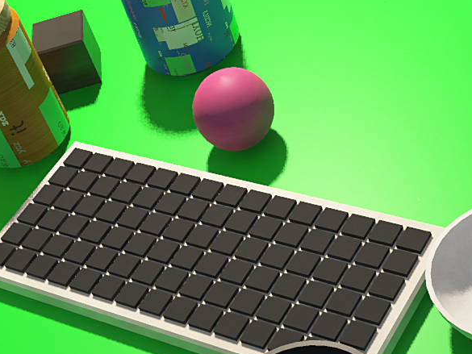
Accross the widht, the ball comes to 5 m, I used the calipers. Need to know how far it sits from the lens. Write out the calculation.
5 m can't be right, so I'll go by the picture.
Physical span ≈ 5.5 cm
Edge pixels: (193, 109), (273, 109)
Span in the image = 273 - 193 = 80 px
Focal length ≈ 1100 px
Distance from the camera = focal length * physical span / span in the image = 1100 * 5.5 / 80 = 75.6 cm
